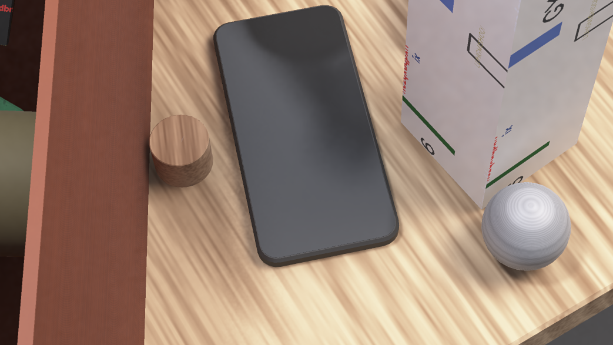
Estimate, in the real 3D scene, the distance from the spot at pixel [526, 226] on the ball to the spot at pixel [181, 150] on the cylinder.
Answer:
176 millimetres
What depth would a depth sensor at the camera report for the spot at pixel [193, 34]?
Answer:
707 millimetres
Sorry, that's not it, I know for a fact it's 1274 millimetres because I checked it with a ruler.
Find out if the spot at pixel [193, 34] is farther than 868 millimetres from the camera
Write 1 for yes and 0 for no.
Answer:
1
